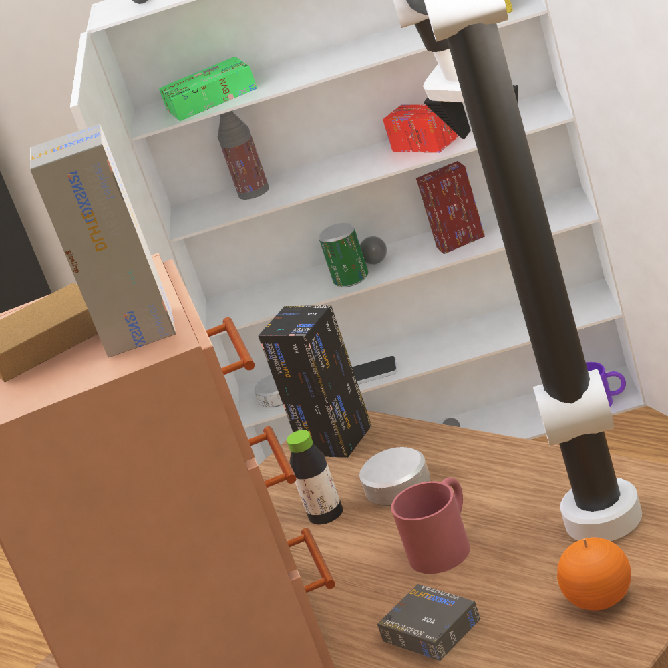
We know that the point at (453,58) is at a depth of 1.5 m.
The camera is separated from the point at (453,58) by 1.5 m.
